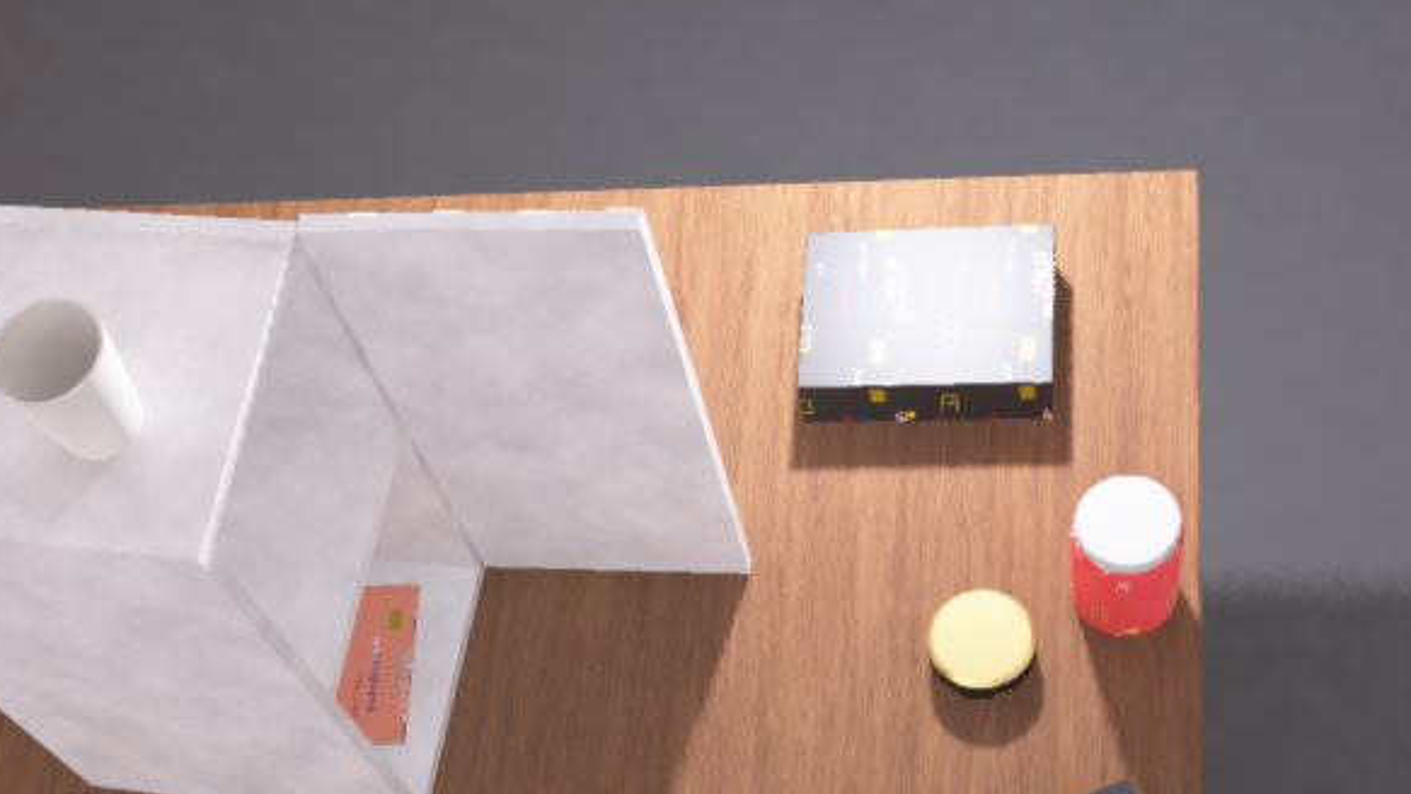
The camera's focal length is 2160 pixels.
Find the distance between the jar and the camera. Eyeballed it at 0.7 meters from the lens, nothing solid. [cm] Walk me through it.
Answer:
Real size ≈ 7.8 cm
Endpoints: (1073, 556), (1179, 556)
Size in pixels = 1179 - 1073 = 106 px
Depth = focal length * real size / size in pixels = 2160 * 7.8 / 106 = 158.9 cm
